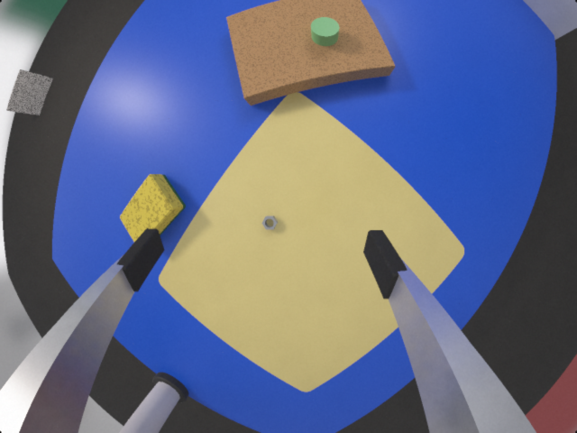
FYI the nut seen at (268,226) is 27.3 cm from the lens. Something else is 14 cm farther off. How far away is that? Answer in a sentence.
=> That would be 41.3 cm.
